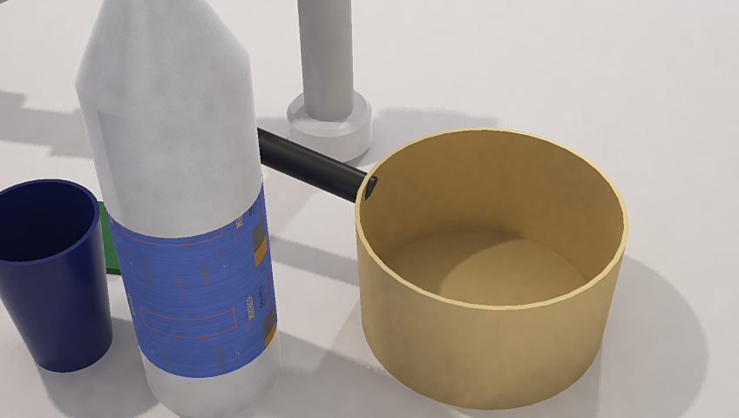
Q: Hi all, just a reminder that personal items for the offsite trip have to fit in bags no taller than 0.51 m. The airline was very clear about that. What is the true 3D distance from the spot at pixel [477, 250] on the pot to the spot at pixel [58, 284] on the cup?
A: 0.296 m
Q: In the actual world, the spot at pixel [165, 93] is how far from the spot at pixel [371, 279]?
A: 0.198 m
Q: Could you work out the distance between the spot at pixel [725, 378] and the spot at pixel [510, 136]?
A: 0.211 m
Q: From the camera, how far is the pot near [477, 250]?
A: 0.744 m
